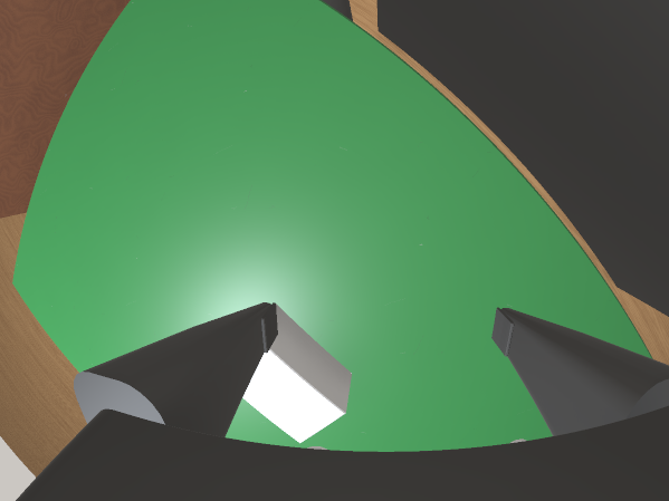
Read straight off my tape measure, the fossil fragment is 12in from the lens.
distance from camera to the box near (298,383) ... 9in.
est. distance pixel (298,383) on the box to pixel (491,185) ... 8in.
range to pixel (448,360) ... 10in.
